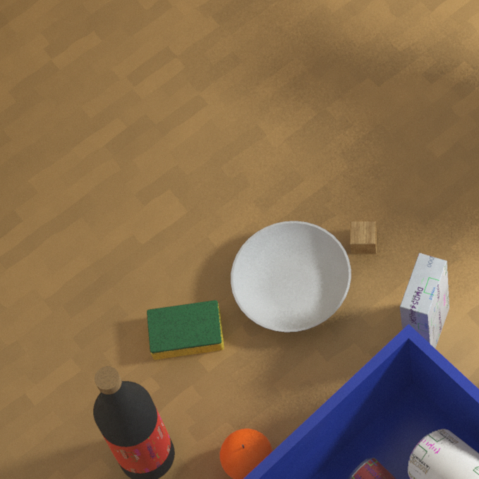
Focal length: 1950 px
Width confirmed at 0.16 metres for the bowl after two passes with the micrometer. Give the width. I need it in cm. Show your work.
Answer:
Physical size = 16.0 cm (from the question)
There's nothing to calculate: the width is 16.0 cm.
